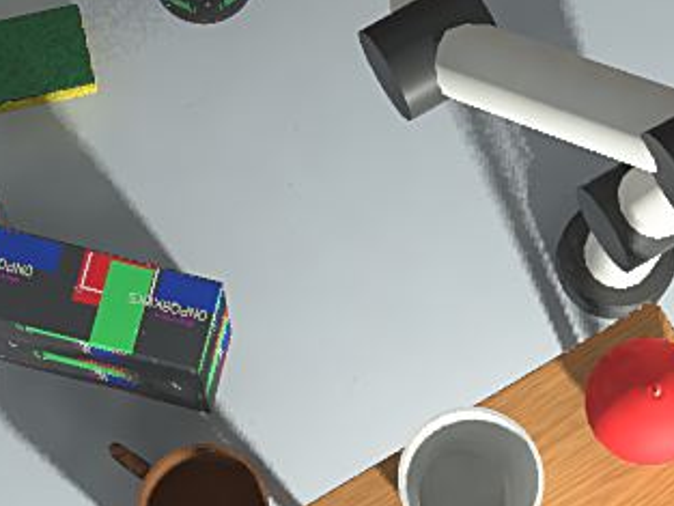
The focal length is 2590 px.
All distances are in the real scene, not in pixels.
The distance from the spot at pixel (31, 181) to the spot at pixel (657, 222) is 0.51 metres.
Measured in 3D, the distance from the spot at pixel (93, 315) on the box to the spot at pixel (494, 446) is 0.27 metres.
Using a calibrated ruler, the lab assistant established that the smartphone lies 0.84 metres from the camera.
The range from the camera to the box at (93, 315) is 1.64 metres.
